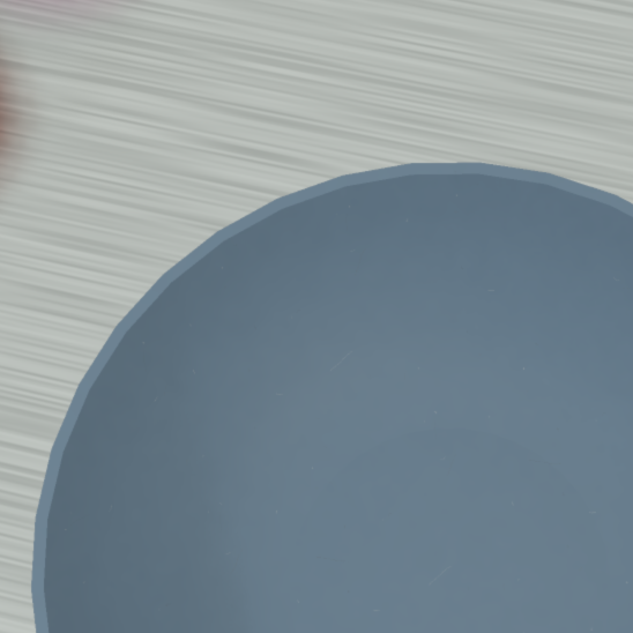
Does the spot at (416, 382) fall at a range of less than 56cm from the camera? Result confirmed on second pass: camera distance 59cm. No.
